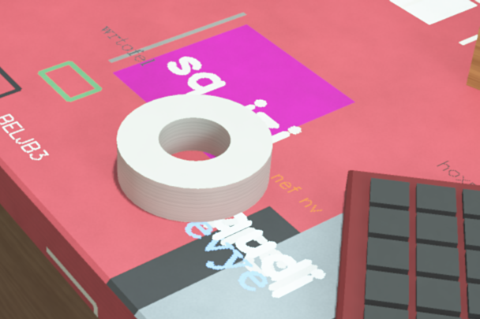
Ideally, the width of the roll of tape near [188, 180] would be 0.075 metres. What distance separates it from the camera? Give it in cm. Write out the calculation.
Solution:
Actual span: about 6.6 cm
Endpoints: (117, 158), (271, 158)
Apparent span = 271 - 117 = 154 px
Focal length: about 1090 px
Depth = focal length * actual span / apparent span = 1090 * 6.6 / 154 = 46.7 cm
